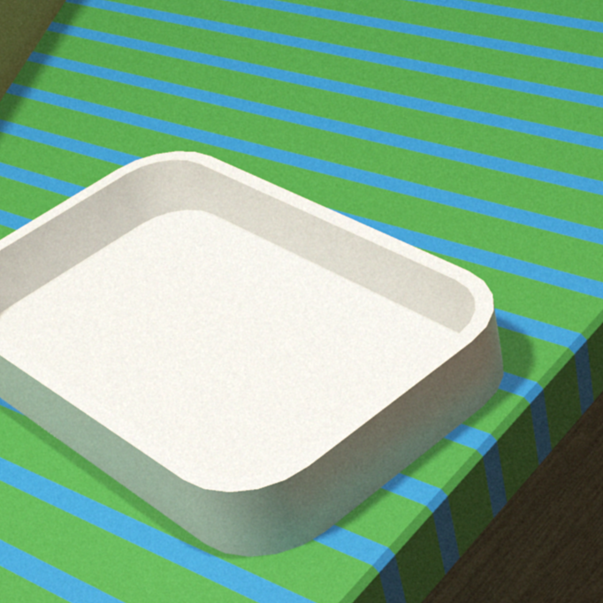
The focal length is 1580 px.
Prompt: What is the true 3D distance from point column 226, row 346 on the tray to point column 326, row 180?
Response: around 10.5 cm

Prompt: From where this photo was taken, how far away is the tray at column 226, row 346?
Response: around 53.1 cm

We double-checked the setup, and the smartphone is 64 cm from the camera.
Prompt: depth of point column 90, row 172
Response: around 65 cm

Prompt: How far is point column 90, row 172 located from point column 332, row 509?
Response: around 24.6 cm

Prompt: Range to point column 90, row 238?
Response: around 59 cm

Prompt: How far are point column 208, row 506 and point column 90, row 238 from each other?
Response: around 17.4 cm

